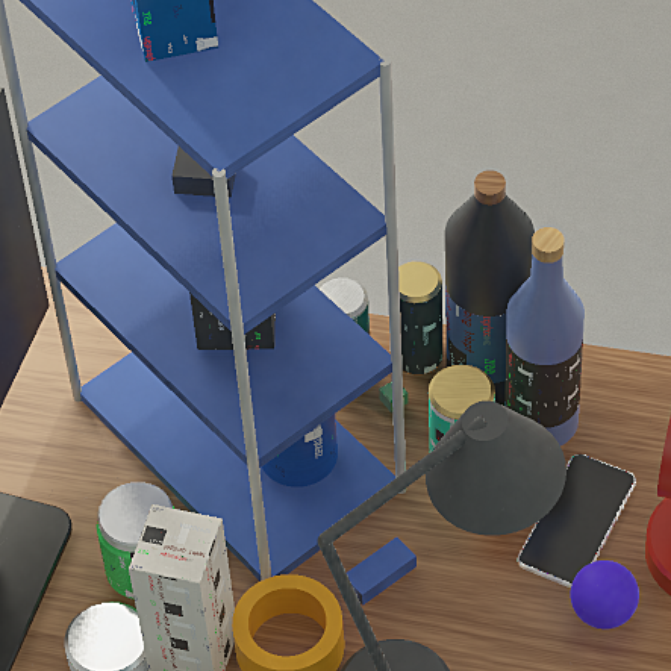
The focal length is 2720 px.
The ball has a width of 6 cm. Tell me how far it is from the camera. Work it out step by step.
True span ≈ 6.0 cm (given)
Opposite edges: (571, 594), (638, 594)
Span in the image = 638 − 571 = 67 px
Depth = focal length × true span ÷ span in the image = 2720 × 6.0 ÷ 67 = 243.6 cm
